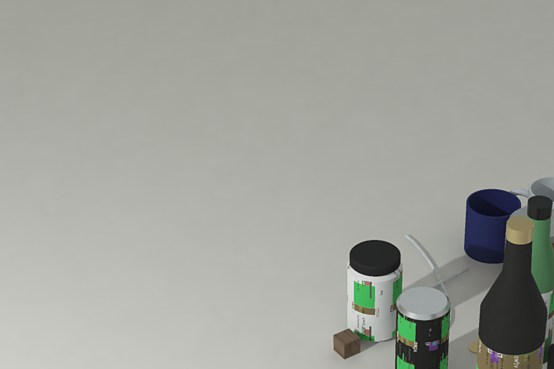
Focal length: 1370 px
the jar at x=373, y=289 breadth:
0.07 m
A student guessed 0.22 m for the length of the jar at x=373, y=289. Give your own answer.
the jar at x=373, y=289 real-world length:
0.13 m
